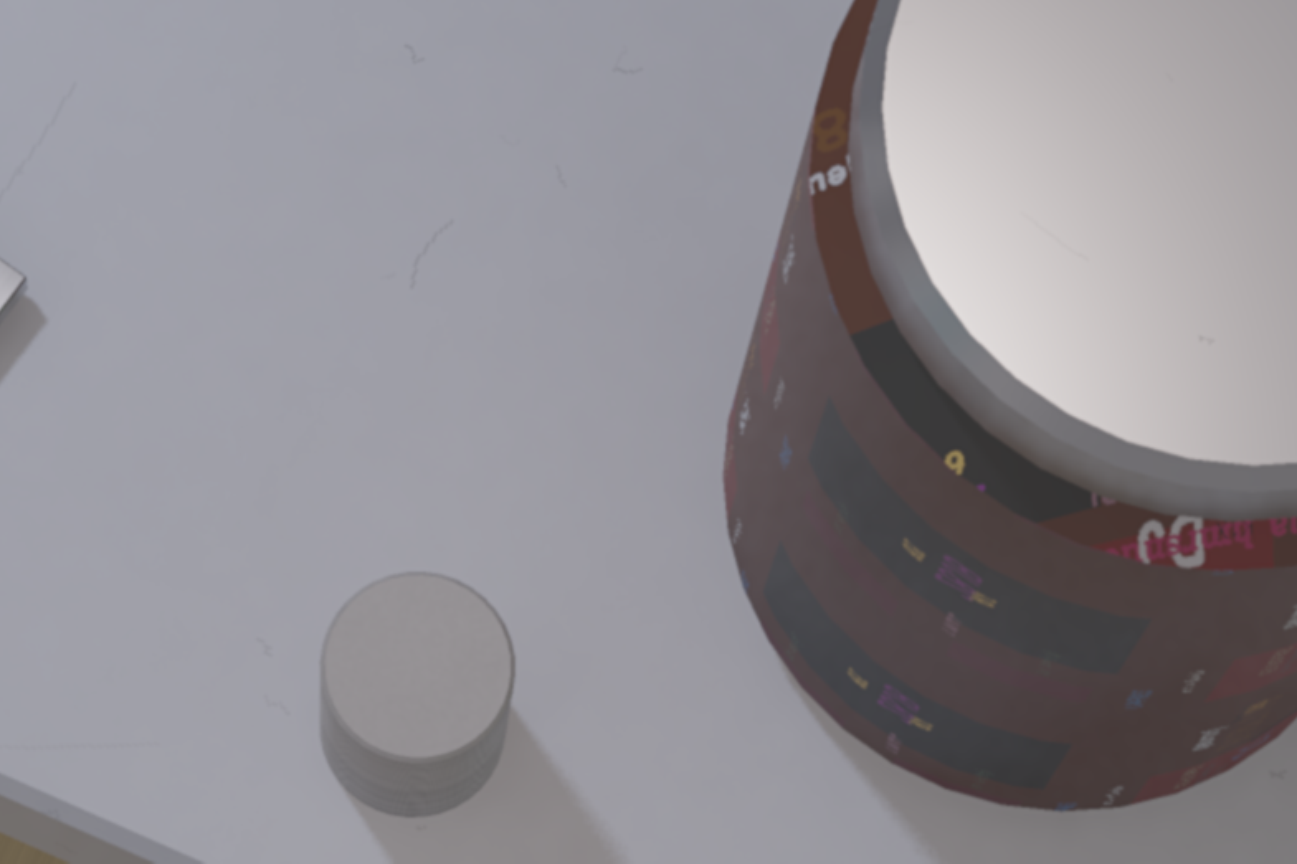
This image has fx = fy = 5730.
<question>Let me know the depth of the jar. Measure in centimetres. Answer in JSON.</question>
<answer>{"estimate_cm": 51.8}</answer>
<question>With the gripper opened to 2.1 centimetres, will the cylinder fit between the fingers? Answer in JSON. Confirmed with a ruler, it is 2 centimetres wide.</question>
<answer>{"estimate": true}</answer>
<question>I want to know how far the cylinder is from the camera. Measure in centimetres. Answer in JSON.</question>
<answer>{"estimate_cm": 59.8}</answer>
